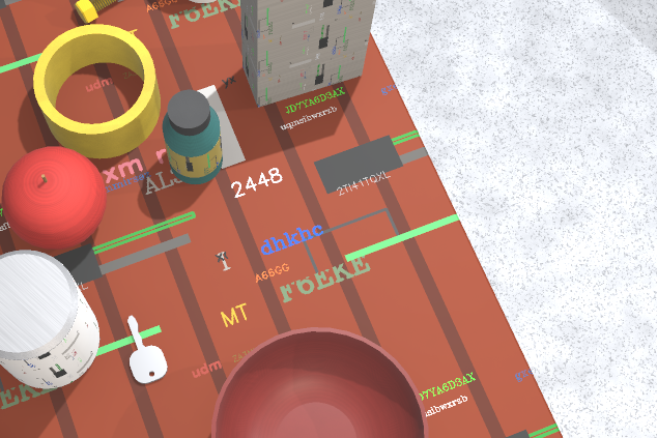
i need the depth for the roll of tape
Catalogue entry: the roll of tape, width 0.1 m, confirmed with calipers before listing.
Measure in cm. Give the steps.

Actual size ≈ 10.0 cm (from the question)
Edges: (42, 113), (154, 69)
Size in the image = √((154 - 42)² + (113 - 69)²) = 120 px
Focal length ≈ 1100 px
Distance from the camera = focal length × actual size / size in the image = 1100 × 10.0 / 120 = 91.7 cm
